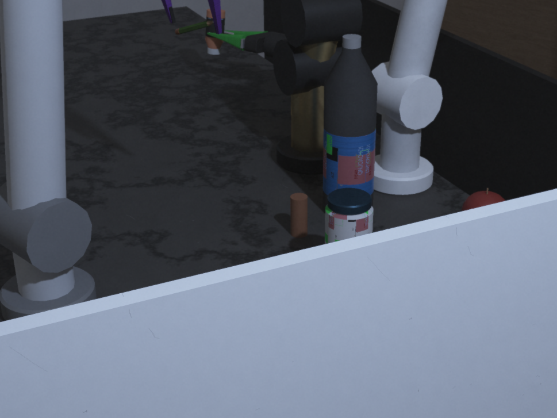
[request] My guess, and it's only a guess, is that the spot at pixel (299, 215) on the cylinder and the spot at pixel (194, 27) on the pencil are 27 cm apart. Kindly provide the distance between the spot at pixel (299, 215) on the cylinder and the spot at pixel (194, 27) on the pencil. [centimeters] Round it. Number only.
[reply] 35
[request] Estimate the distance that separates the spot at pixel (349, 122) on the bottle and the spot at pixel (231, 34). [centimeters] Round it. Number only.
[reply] 75
